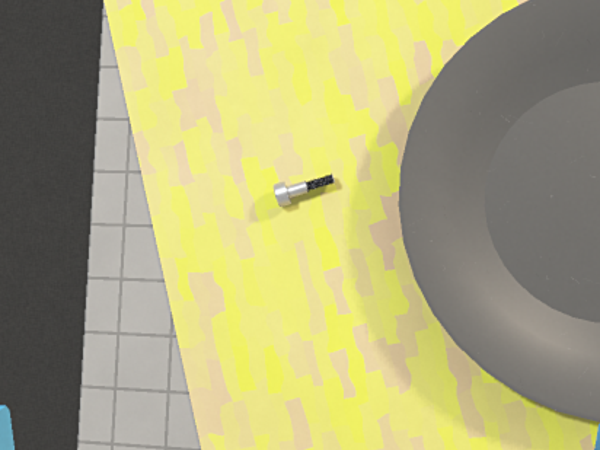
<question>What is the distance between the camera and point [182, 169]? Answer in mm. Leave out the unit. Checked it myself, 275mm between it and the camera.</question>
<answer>275</answer>
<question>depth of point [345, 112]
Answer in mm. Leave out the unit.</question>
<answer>271</answer>
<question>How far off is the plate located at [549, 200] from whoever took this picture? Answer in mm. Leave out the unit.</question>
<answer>256</answer>
